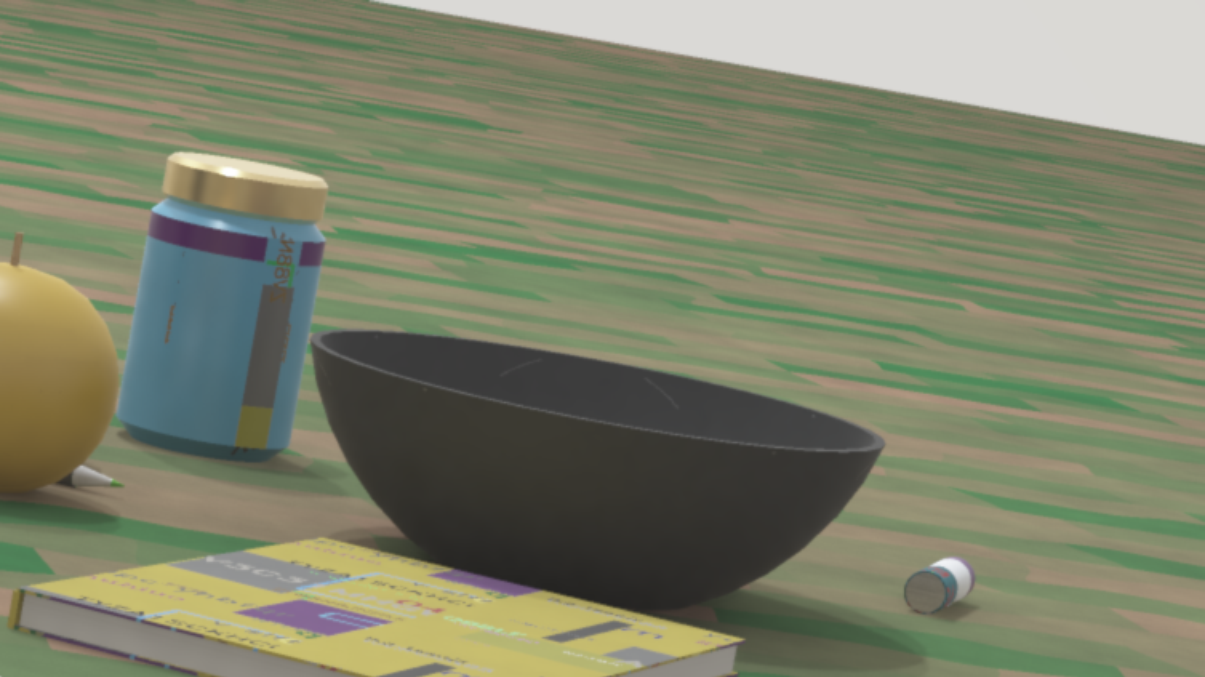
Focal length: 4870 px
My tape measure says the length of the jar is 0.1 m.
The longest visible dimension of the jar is 0.1 m.
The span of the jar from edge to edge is 0.06 m.
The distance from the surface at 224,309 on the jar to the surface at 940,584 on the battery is 0.26 m.
